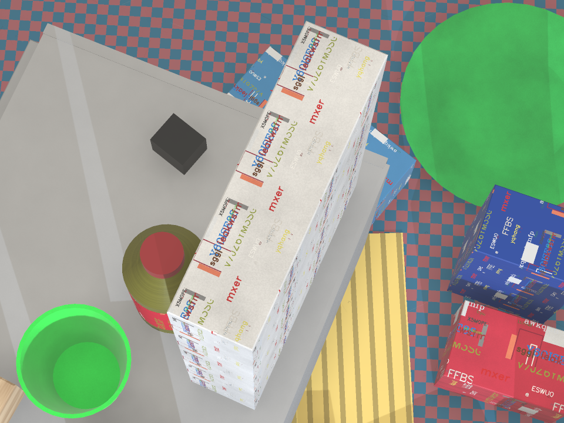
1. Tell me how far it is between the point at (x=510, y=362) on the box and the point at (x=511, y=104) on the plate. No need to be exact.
Estimated: 28 cm.
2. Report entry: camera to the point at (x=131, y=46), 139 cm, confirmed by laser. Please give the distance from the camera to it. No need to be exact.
139 cm.
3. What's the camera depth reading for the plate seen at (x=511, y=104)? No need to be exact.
The camera is 137 cm from the plate seen at (x=511, y=104).
